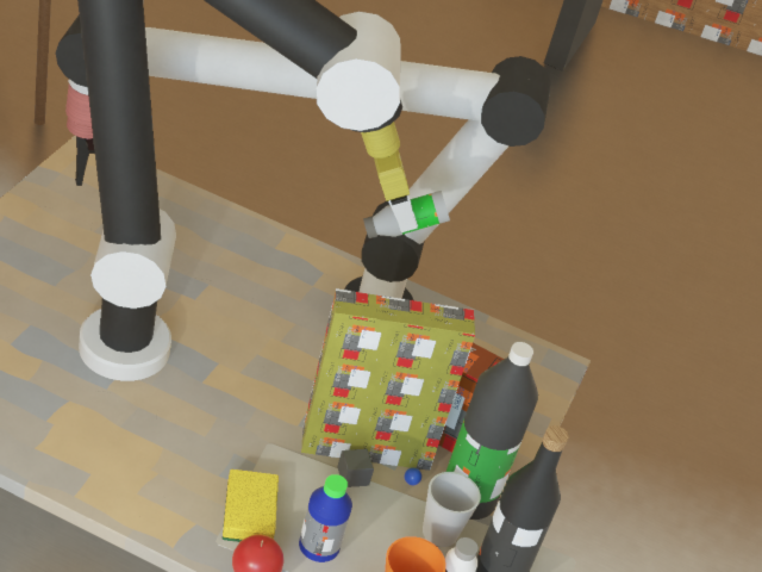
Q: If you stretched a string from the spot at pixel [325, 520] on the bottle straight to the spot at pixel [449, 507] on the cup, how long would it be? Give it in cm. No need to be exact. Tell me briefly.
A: It comes to 23 cm.
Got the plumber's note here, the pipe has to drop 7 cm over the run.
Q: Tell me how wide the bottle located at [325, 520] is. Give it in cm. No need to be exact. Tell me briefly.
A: I'd say 6 cm.
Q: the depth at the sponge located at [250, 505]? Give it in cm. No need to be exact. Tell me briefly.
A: Close to 196 cm.
